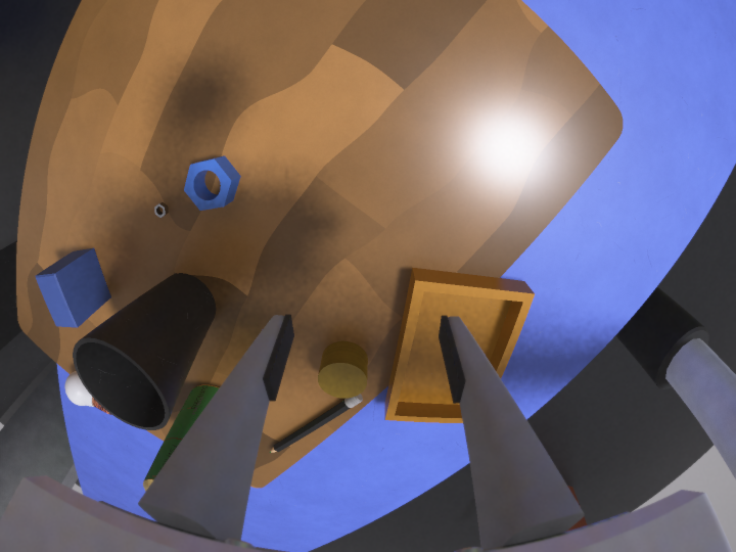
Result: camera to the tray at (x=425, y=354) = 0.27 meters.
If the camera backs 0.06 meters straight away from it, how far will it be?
It works out to 0.33 meters.
